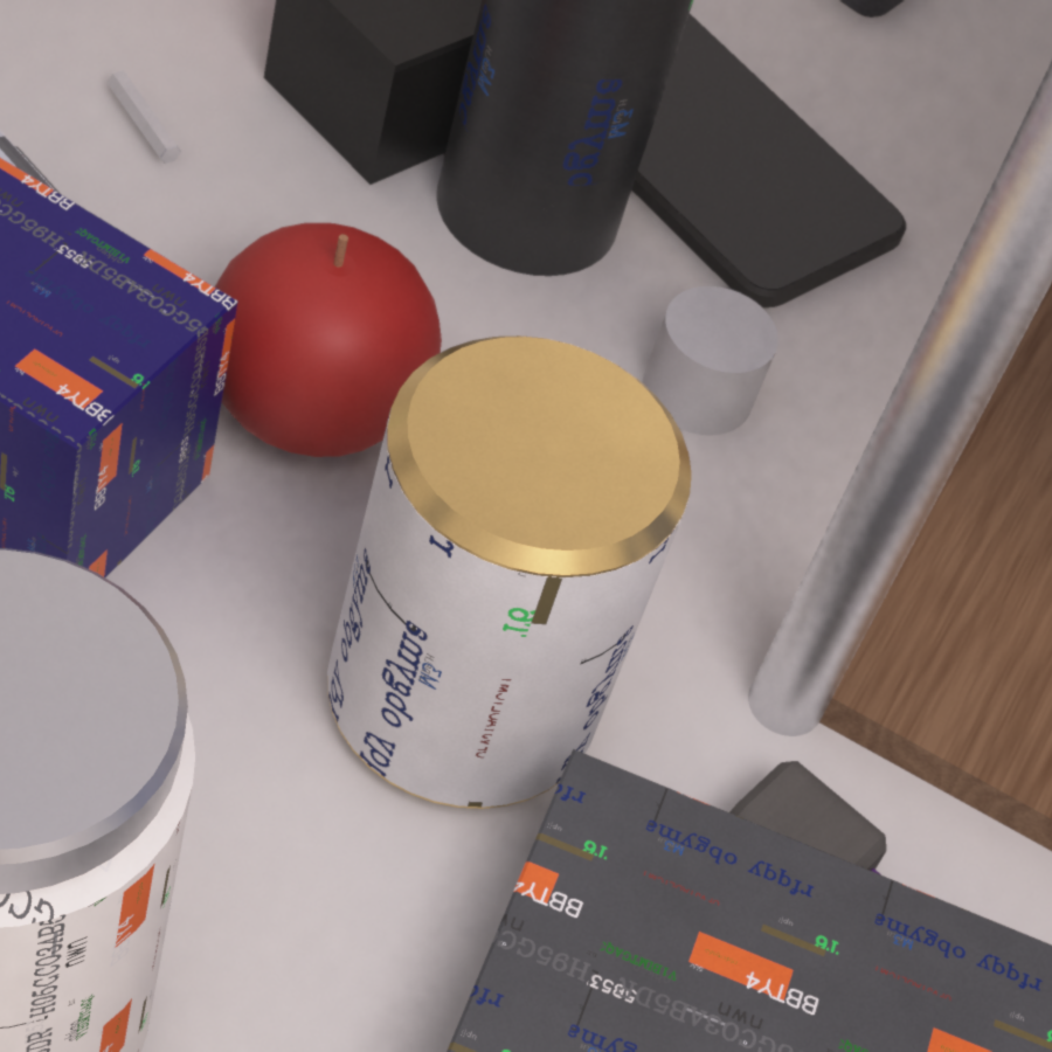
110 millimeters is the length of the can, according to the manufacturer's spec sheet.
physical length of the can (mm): 110
